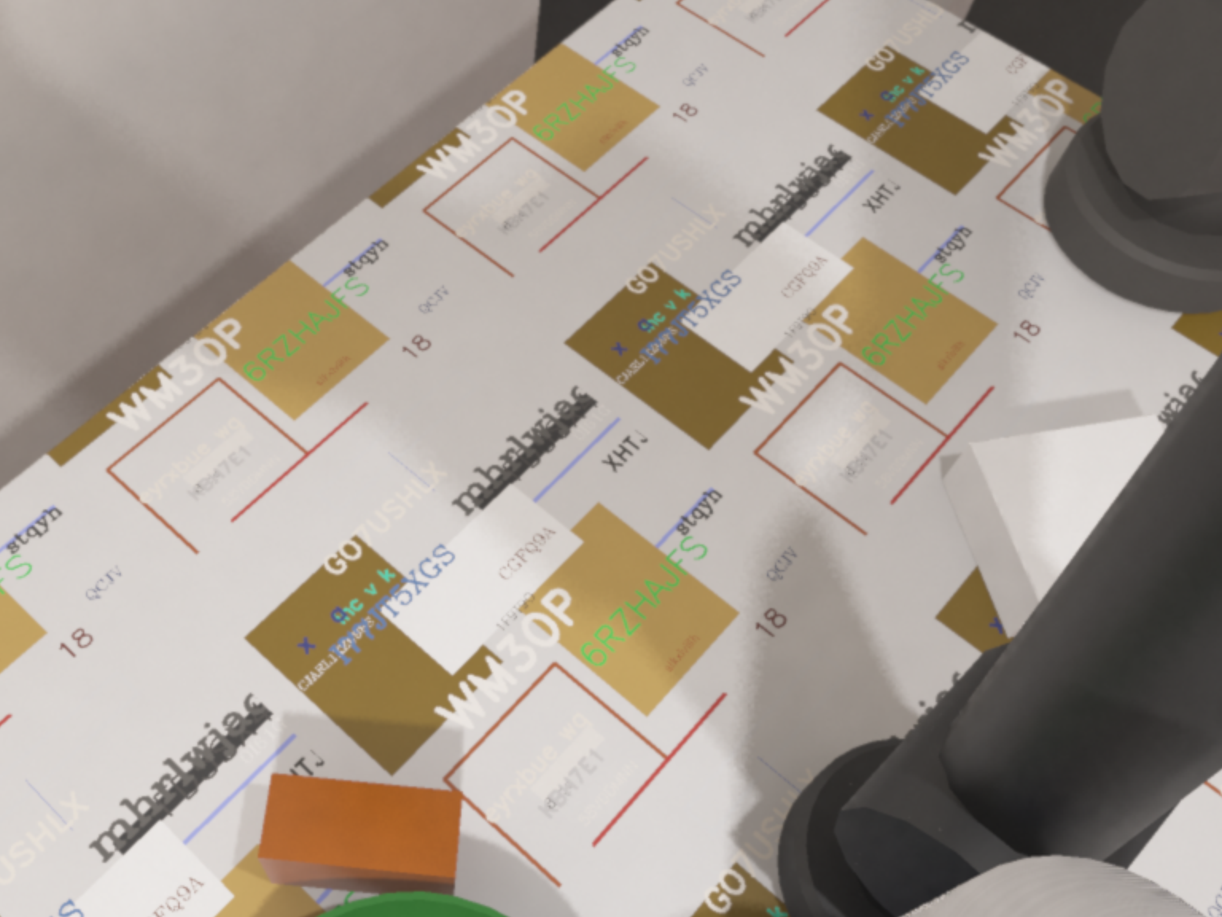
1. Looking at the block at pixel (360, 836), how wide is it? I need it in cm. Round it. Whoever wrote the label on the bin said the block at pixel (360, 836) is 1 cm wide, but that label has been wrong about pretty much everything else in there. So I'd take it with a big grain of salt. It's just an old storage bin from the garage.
5 cm
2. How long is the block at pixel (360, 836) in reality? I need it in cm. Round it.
8 cm
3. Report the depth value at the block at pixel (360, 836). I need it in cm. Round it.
49 cm
